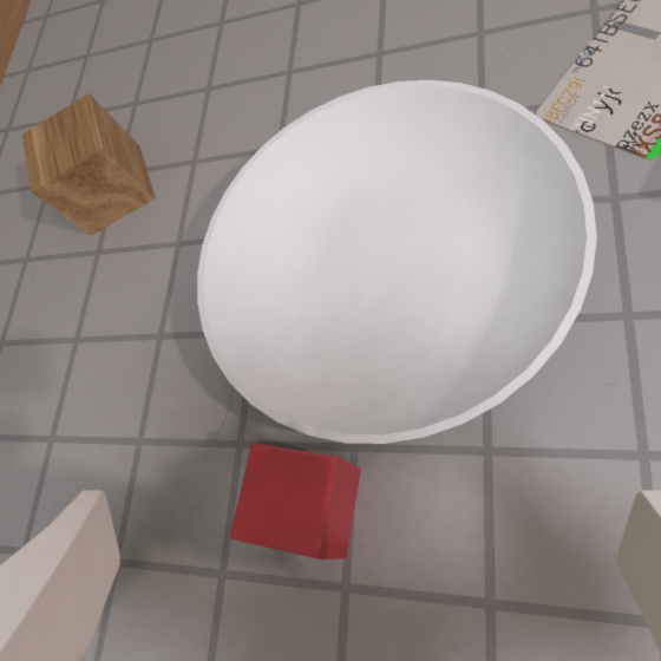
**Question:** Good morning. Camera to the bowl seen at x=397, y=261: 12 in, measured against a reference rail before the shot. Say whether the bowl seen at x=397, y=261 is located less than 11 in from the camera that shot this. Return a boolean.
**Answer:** false

